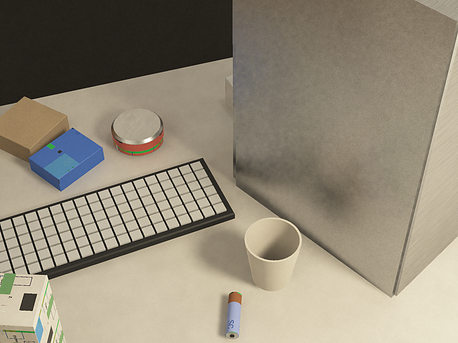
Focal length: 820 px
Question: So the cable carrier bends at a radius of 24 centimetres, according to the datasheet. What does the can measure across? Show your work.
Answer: Distance ≈ 133.4 cm
Opposite edges: (112, 135), (163, 129)
Span in pixels = √((163 − 112)² + (135 − 129)²) = 51 px
Real span = distance × span in pixels / focal length = 133.4 × 51 / 820 = 8.3 cm
